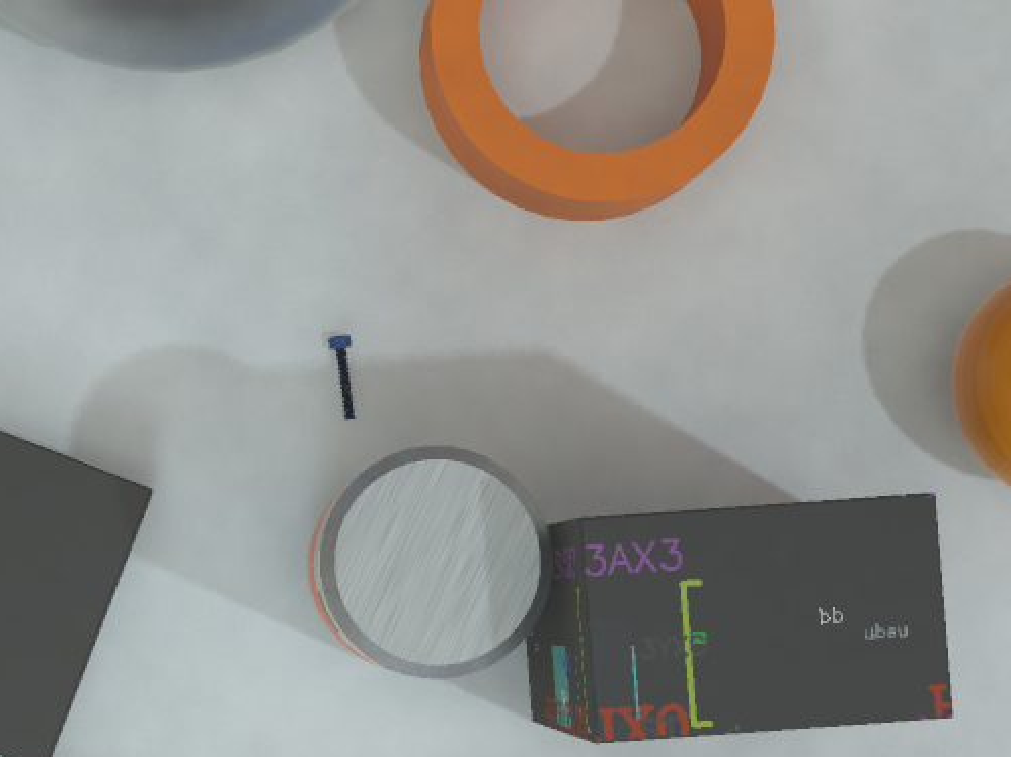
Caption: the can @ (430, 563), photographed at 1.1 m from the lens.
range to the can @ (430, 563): 1.1 m.
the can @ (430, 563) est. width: 0.084 m.
